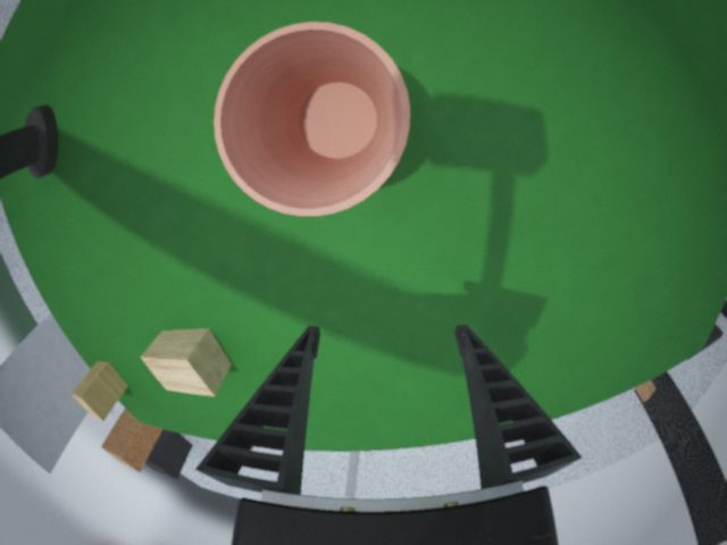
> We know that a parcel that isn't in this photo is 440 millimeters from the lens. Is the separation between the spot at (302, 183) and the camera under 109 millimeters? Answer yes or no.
no
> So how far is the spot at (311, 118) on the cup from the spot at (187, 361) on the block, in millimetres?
228
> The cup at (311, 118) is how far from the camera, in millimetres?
153
